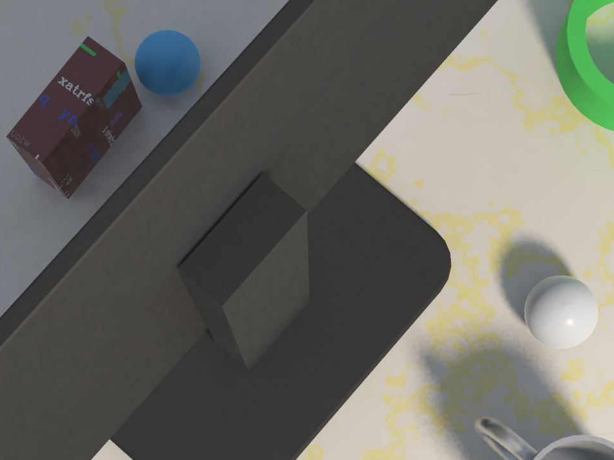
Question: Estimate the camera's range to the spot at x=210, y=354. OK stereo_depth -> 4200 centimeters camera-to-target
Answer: About 95.8 centimeters, going by the photo. Is 4200 centimeters a typo?

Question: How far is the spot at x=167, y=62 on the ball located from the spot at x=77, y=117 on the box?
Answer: Estimated: 8.6 centimeters.

